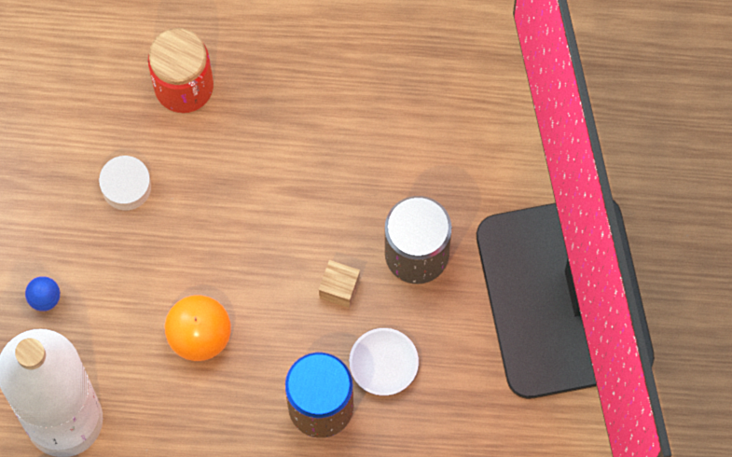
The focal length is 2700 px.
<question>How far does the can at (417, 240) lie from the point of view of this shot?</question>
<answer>The distance between the lens and the can at (417, 240) is 3 m.</answer>
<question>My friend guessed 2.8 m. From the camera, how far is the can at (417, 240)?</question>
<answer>The depth of the can at (417, 240) is 3 m.</answer>
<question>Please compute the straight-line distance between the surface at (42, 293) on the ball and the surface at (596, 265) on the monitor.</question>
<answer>The vector from the surface at (42, 293) on the ball to the surface at (596, 265) on the monitor has a length of 0.7 m.</answer>
